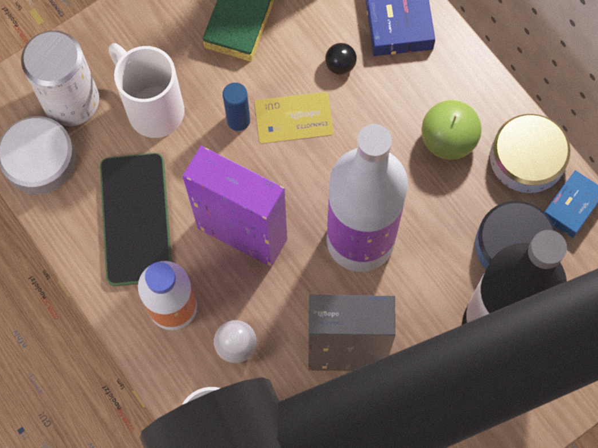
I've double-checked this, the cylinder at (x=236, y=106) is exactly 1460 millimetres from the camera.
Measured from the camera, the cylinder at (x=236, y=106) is 1460 millimetres away.
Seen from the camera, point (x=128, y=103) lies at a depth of 1446 millimetres.
